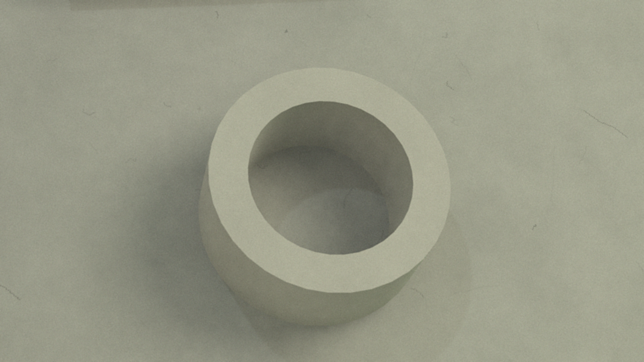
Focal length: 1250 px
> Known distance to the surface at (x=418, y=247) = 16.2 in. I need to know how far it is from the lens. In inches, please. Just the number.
16.2
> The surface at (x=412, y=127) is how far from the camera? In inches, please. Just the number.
16.9
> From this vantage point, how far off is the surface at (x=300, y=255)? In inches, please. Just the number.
15.9
